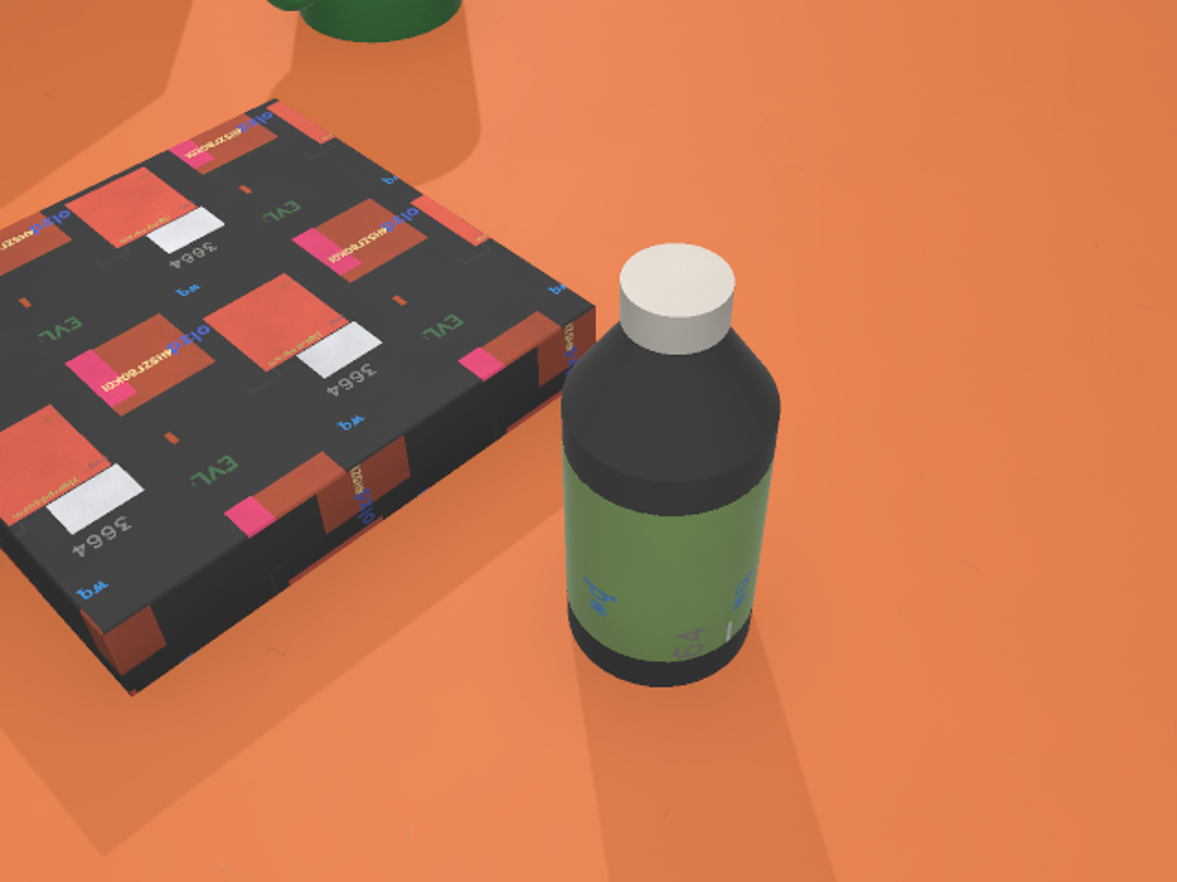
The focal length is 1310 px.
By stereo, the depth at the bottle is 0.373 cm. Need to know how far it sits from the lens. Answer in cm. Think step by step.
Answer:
0.373 cm can't be right, so I'll go by the picture.
True size ≈ 6.0 cm
Opposite edges: (563, 464), (773, 464)
Apparent size = 773 − 563 = 210 px
Distance = focal length × true size / apparent size = 1310 × 6.0 / 210 = 37.4 cm
